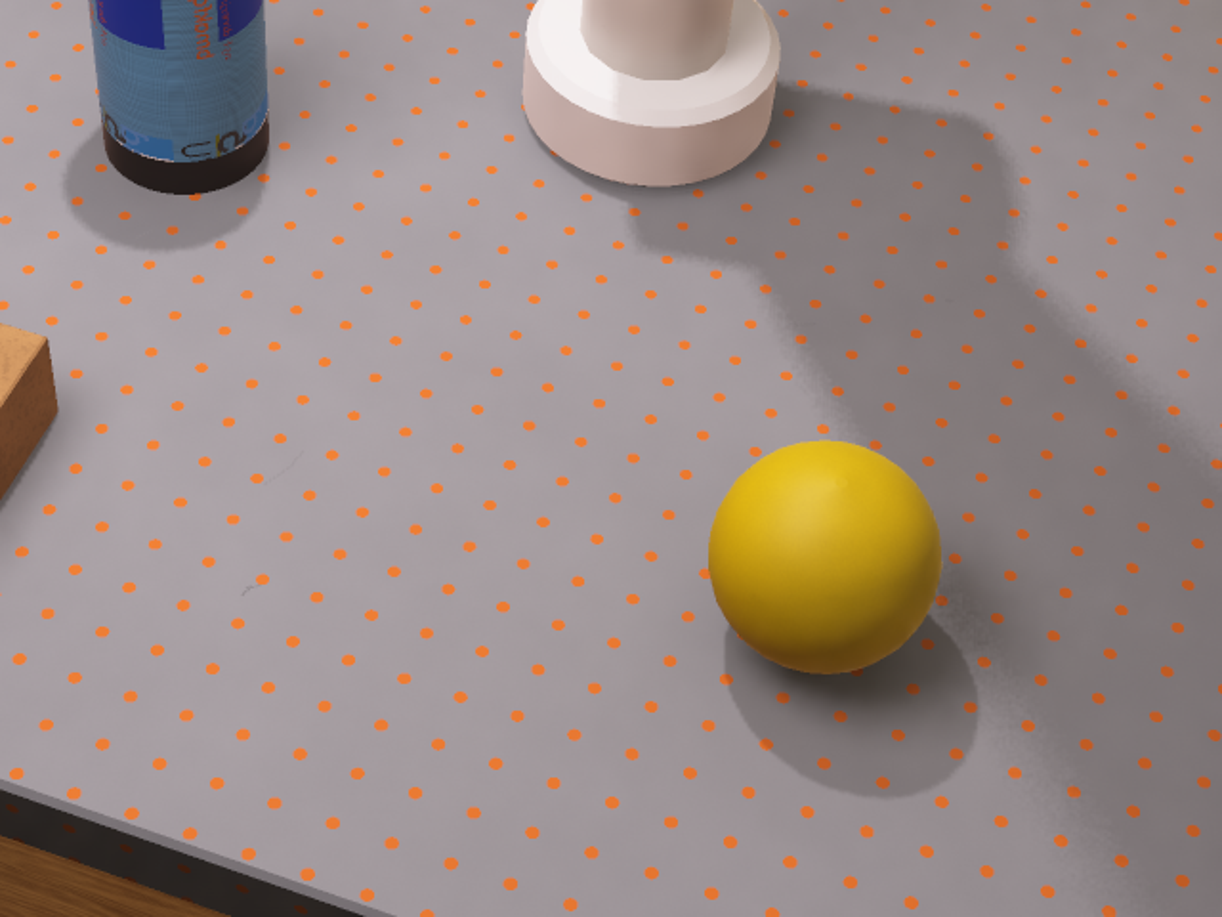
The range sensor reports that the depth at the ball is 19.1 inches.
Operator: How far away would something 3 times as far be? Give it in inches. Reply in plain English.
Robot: Going by the figure you gave, it's 57.3 inches.
